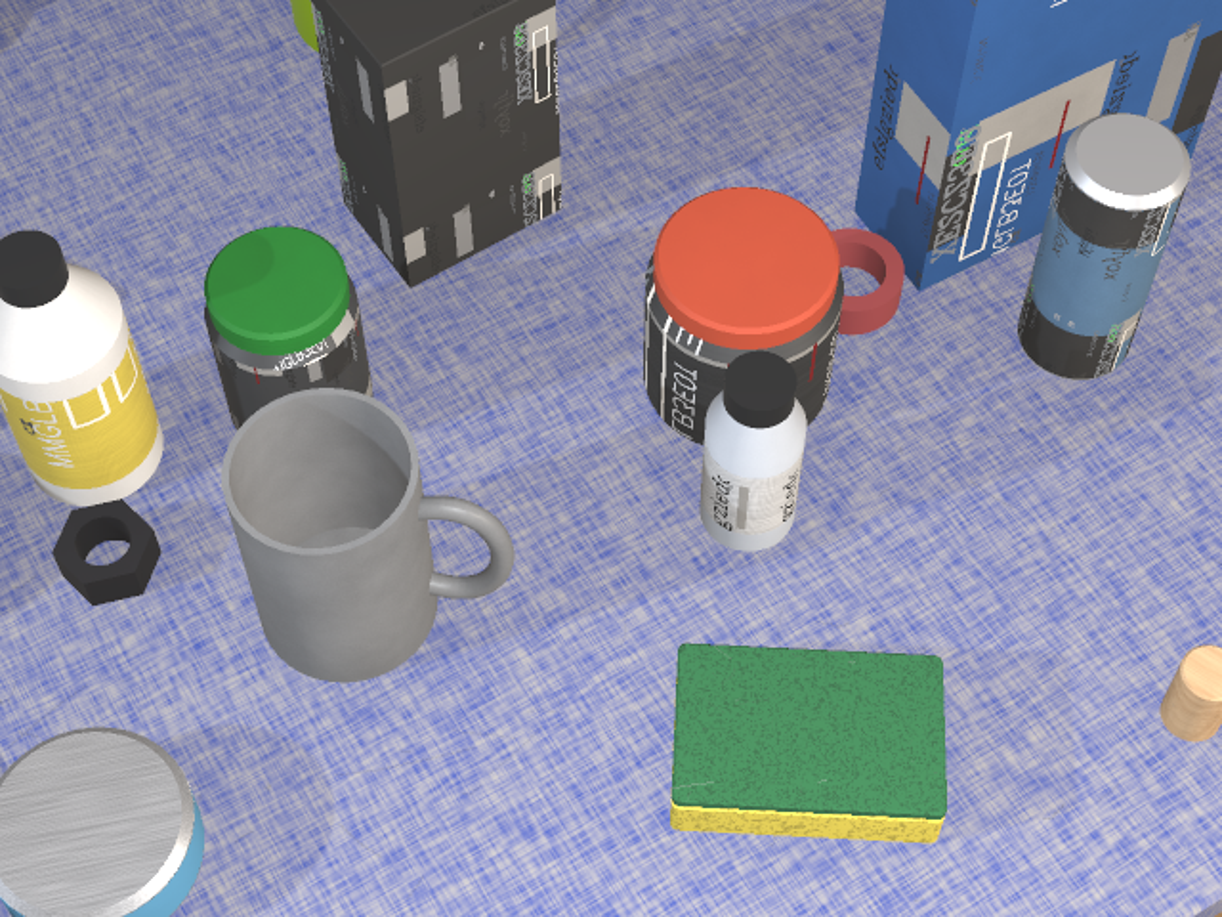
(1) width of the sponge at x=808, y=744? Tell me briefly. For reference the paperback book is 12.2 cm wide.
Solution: 7.6 cm wide.
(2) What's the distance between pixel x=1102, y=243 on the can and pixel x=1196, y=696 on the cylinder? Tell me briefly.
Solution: ~19.5 cm
